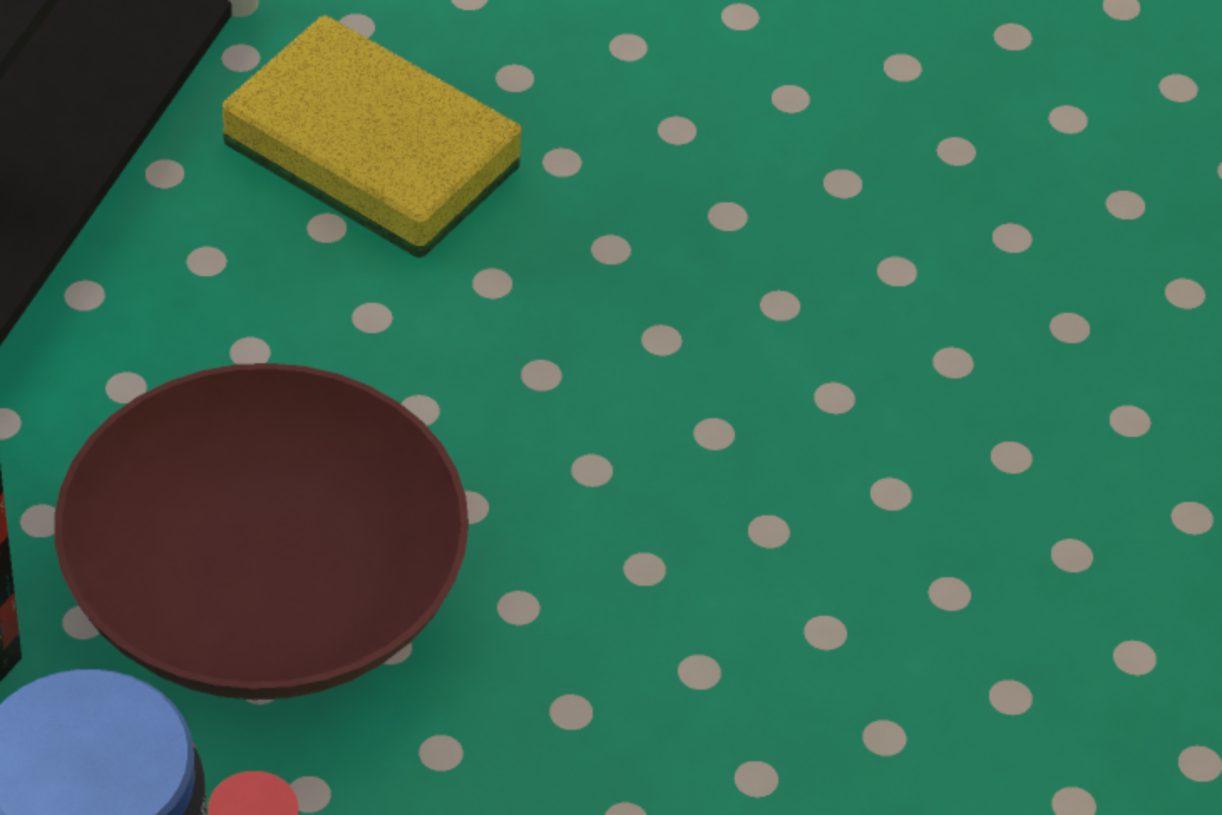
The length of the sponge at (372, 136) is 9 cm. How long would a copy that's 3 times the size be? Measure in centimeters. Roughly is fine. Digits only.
27
